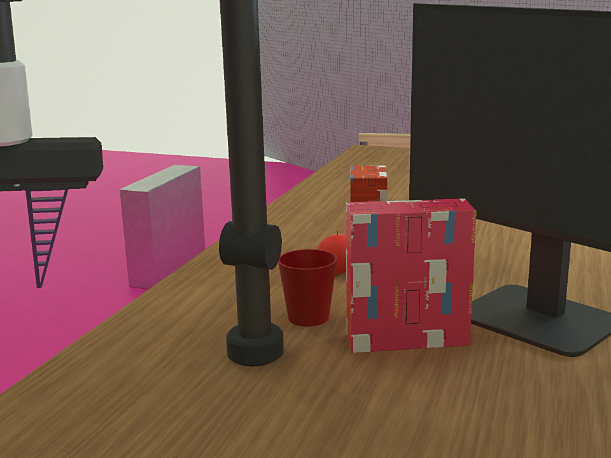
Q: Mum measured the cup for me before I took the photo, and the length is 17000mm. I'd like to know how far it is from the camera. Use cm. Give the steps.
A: 17000mm can't be right, so I'll go by the picture.
Real size ≈ 12.3 cm
Opposite edges: (307, 249), (307, 326)
Apparent size = 326 - 249 = 77 px
Focal length ≈ 780 px
Distance = focal length × real size / apparent size = 780 × 12.3 / 77 = 124.6 cm
